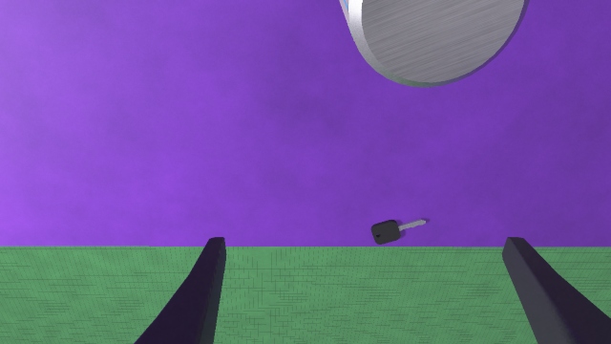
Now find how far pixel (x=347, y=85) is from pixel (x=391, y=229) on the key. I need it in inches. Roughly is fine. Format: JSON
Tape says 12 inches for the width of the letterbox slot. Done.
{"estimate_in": 5}

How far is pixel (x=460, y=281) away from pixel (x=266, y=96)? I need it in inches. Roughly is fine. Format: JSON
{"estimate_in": 61}

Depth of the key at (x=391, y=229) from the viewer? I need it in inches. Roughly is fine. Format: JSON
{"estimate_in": 15}

